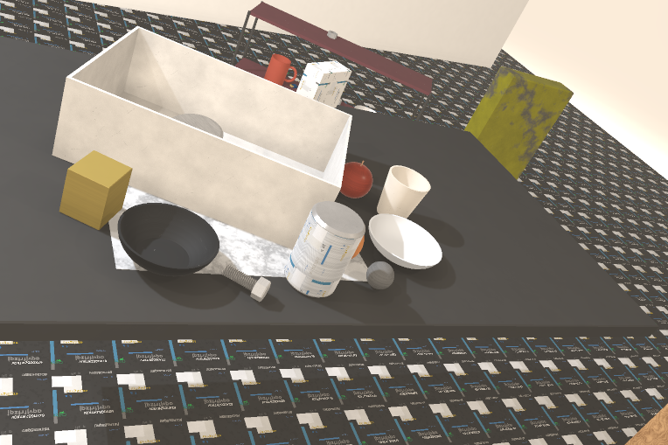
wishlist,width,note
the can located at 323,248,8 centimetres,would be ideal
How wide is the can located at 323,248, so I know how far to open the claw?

About 7 centimetres.

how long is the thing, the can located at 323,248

13 centimetres.

